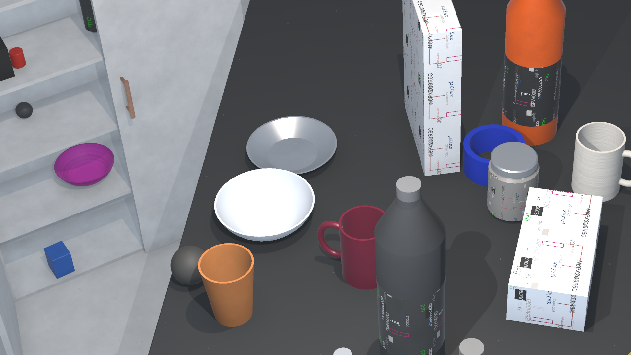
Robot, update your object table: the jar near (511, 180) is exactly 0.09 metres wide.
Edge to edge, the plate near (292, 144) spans 0.18 metres.
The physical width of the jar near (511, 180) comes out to 0.09 metres.
